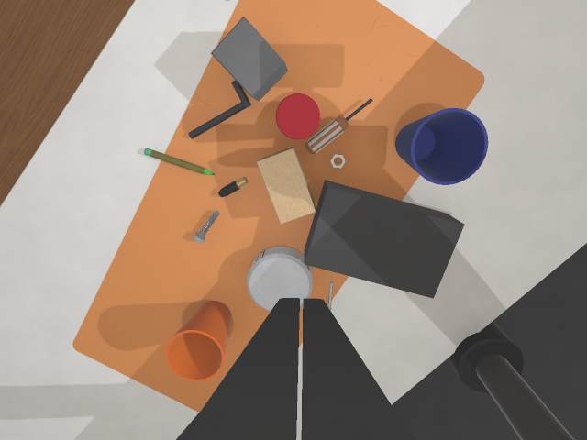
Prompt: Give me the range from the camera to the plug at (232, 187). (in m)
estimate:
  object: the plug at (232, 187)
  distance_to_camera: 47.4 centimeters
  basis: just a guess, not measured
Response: The camera is 0.433 m from the plug at (232, 187).

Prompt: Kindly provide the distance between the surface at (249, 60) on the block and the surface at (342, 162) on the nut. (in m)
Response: ~0.158 m

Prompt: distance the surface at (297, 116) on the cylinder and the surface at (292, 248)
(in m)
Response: Around 0.185 m, point to point.

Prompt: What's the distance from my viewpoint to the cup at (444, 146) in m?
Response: Roughly 0.395 m from the viewpoint.

